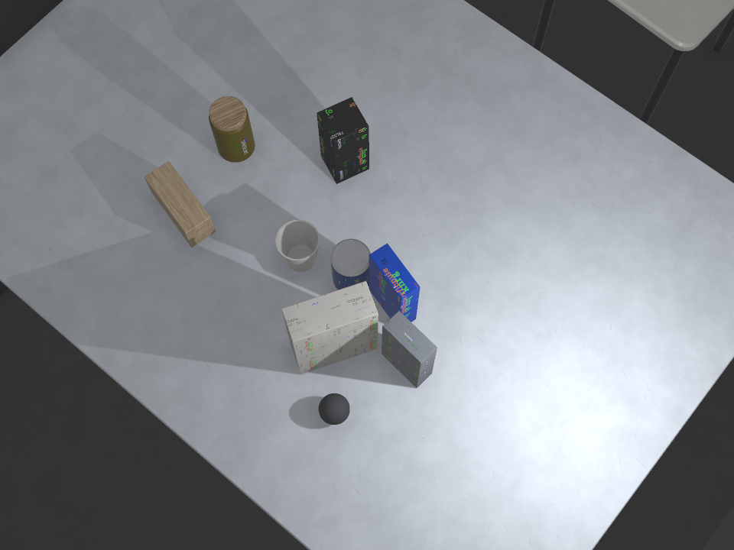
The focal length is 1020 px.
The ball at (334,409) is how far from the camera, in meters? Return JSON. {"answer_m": 1.81}
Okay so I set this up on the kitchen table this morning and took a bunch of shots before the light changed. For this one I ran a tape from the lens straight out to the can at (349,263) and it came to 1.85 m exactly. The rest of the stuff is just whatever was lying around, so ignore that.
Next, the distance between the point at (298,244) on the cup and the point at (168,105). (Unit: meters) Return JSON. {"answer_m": 0.42}
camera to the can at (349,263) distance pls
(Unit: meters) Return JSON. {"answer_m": 1.85}
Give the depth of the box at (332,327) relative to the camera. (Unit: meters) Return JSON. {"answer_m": 1.71}
